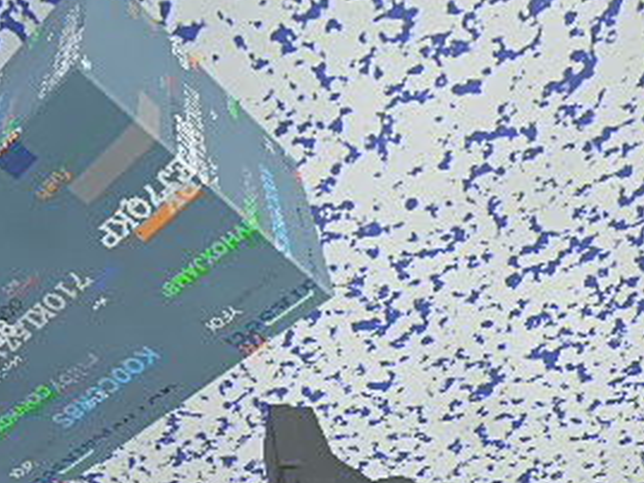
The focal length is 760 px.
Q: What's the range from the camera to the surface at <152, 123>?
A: Around 15.5 cm.
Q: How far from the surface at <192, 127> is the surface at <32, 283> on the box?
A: About 5.1 cm, straight-line.
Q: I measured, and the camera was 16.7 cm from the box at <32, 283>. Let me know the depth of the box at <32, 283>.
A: It's 16.7 cm.
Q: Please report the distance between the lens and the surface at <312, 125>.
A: 23.4 cm from the camera.
